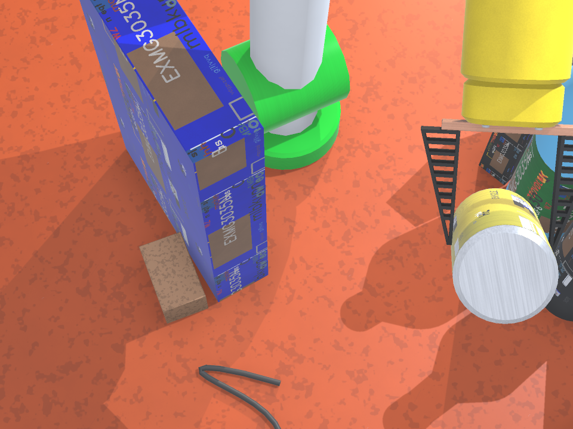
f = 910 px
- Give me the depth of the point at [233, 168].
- 71.8 centimeters
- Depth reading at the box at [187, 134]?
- 68.5 centimeters
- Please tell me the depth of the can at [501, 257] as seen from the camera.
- 57.2 centimeters
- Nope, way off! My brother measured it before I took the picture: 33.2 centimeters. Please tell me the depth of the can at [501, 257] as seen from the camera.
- 33.2 centimeters
